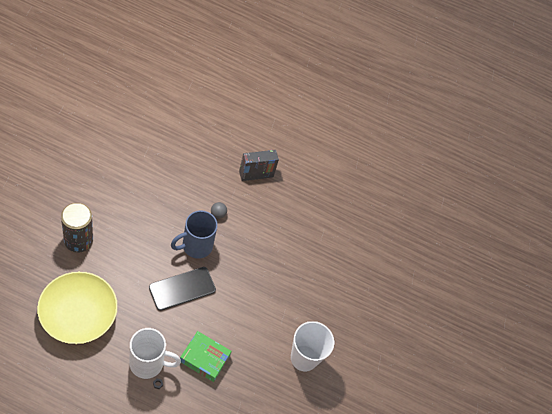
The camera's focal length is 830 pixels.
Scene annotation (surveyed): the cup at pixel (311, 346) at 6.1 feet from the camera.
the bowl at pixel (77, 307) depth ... 6 feet
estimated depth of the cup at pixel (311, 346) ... 6.1 feet
